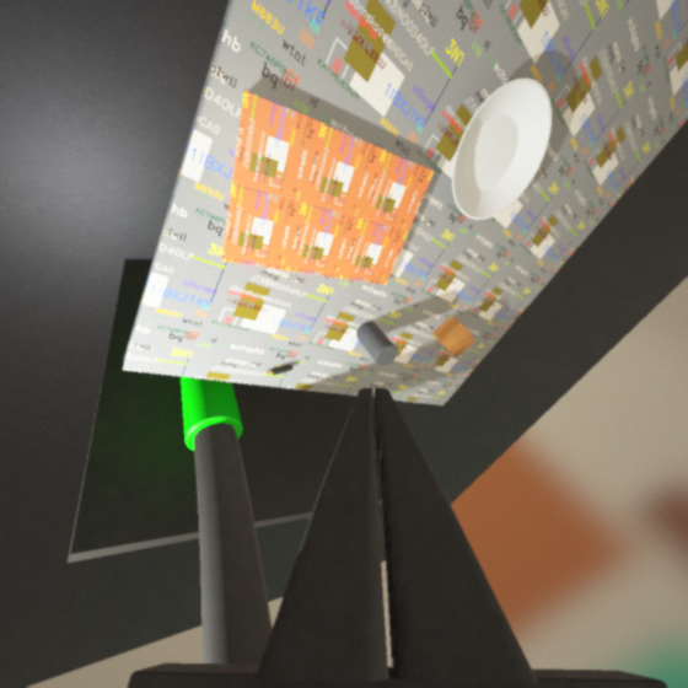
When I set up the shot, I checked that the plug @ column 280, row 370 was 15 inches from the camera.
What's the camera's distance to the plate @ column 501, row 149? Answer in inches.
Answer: About 13 inches.
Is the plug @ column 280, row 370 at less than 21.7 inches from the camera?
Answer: Yep.
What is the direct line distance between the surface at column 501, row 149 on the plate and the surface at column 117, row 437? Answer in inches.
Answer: About 22.6 inches.
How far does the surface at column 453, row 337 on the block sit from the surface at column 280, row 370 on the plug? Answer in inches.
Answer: About 9.9 inches.
